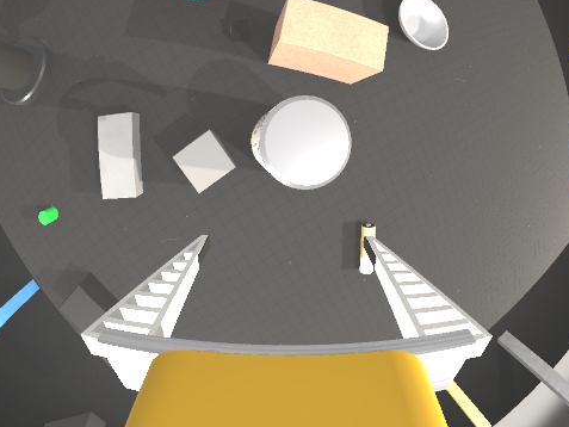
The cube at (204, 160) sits 26.1 centimetres from the camera.
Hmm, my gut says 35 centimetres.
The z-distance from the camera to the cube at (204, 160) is 26.1 centimetres.
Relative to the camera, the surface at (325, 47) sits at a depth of 21.8 centimetres.
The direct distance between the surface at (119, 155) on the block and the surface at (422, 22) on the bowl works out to 41.9 centimetres.
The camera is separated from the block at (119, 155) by 26.1 centimetres.
